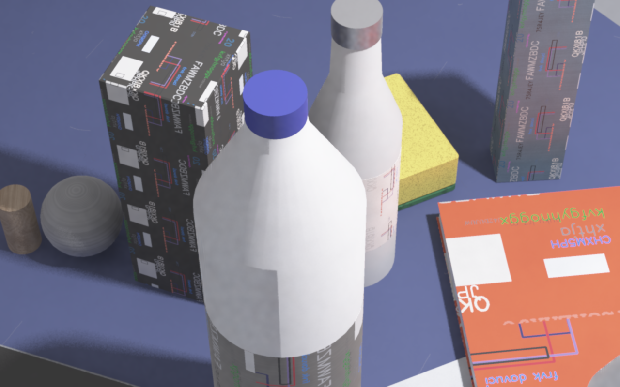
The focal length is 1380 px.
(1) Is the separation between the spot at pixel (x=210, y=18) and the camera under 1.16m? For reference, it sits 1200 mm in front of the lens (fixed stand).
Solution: no
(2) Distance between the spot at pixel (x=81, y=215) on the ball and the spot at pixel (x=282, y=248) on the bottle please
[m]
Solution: 0.319m
